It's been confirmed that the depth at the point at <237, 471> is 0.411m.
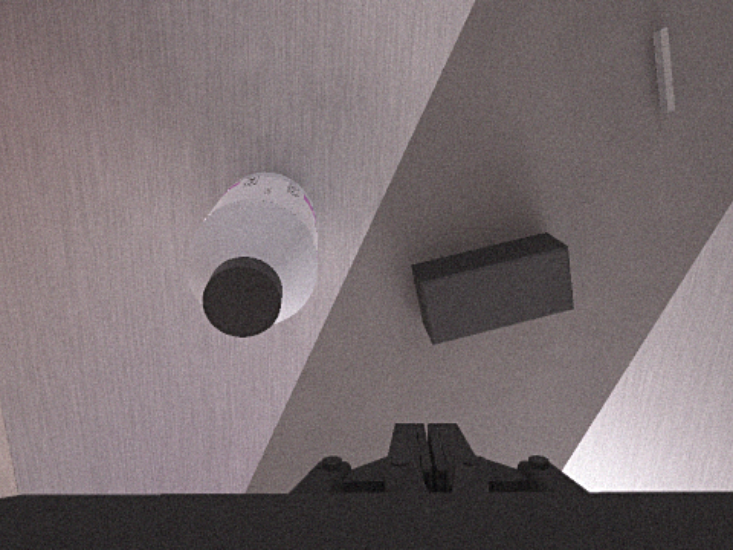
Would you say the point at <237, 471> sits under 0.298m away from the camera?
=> No.
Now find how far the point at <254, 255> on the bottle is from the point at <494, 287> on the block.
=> Approx. 0.166m.
